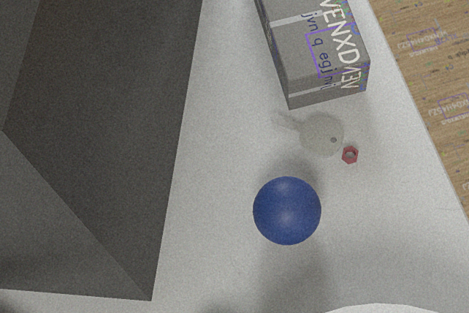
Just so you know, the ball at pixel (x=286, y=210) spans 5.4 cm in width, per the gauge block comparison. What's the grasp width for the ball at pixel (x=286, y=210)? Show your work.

Physical size: about 5.4 cm (from the question)
So the width is 5.4 cm.
